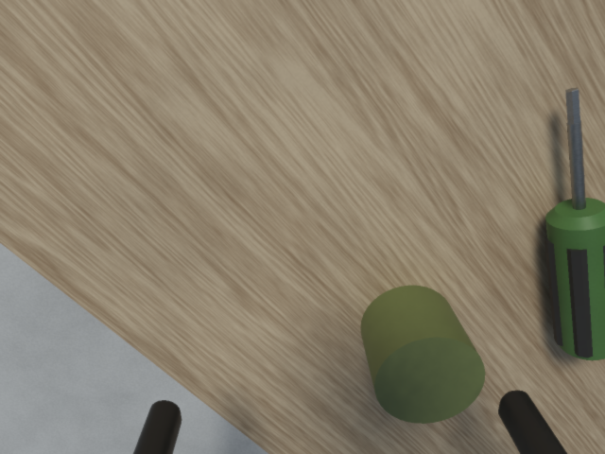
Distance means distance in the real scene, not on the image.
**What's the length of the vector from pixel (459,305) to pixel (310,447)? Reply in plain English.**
Somewhere around 3.7 inches.

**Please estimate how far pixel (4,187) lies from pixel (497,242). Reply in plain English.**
Straight line: 6.8 inches.

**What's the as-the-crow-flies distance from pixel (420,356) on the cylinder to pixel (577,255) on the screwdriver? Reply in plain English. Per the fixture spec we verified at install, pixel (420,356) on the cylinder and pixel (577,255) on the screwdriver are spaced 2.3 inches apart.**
Based on your figure, 2.3 inches.

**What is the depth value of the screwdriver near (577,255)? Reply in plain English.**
It's 5.6 inches away.

